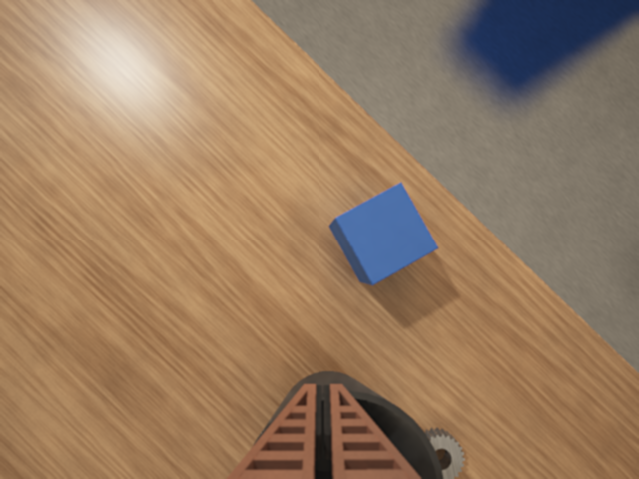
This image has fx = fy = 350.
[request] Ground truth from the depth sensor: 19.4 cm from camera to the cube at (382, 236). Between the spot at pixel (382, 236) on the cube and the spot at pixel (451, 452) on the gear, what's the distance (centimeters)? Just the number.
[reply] 14.5
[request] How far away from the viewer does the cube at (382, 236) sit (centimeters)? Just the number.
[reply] 19.4
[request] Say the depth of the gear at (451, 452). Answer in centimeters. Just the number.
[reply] 22
